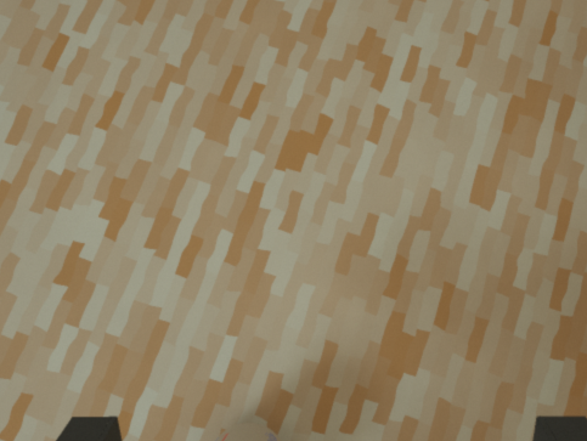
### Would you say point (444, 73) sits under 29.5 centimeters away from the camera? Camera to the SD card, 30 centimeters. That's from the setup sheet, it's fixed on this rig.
no

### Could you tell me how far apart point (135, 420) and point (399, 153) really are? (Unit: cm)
~27.2 centimeters

